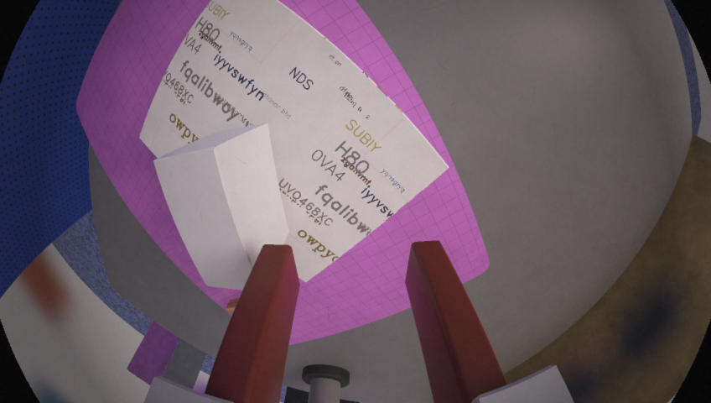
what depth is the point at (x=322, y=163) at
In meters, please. 0.132 m
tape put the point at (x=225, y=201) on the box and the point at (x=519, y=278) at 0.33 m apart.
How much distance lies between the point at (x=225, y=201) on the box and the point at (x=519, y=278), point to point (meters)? 0.33 m
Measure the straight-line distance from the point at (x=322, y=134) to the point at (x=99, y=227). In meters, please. 0.441 m
